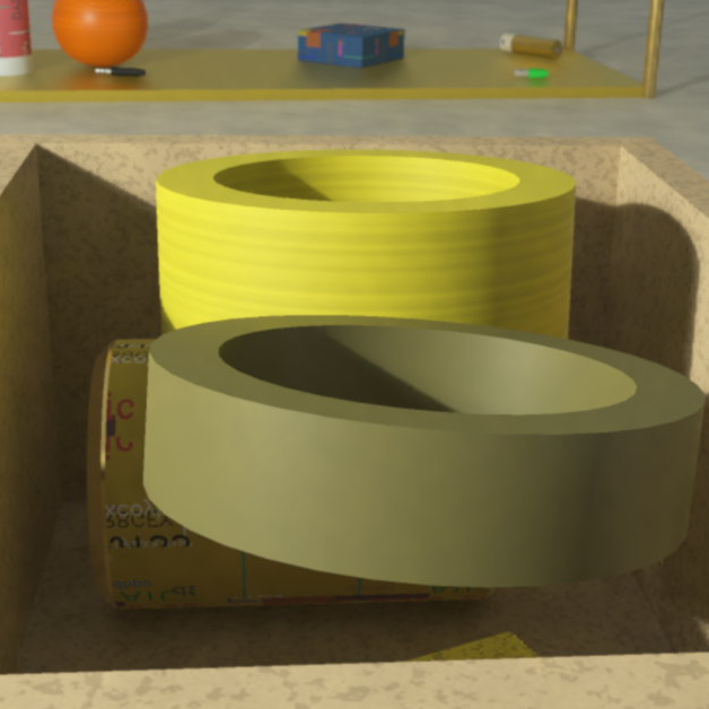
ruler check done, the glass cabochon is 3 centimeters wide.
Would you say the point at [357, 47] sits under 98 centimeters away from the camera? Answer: No.
